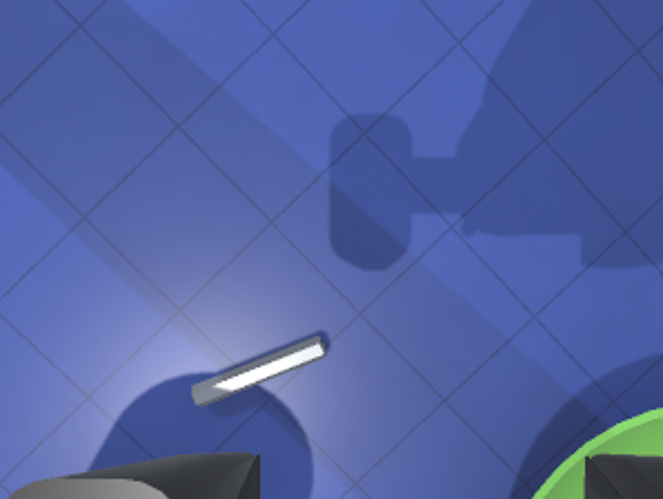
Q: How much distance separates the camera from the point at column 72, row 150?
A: 22 cm
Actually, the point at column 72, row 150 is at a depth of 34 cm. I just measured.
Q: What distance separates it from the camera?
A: 34 cm
